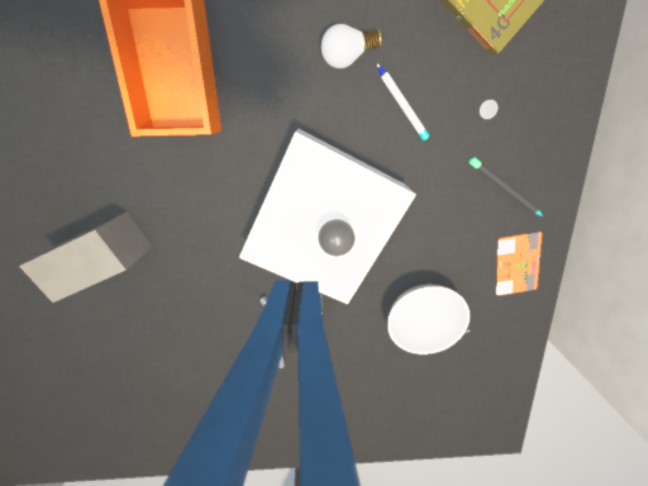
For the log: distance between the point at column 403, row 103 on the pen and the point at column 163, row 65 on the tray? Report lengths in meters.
About 0.252m.
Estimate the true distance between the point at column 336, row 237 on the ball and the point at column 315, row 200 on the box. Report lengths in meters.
About 0.051m.
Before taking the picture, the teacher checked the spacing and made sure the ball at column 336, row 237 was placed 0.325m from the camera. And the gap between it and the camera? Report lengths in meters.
0.325m.
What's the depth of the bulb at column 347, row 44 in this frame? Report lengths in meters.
About 0.305m.
